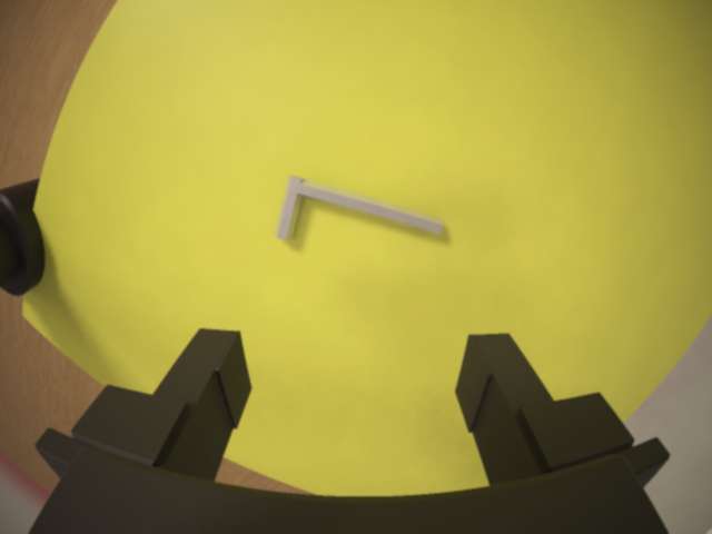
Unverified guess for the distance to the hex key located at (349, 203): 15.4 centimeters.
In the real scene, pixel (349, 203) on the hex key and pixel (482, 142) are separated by 8.2 centimeters, point to point.
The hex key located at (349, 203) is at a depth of 16.3 centimeters.
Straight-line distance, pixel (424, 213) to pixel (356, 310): 7.1 centimeters.
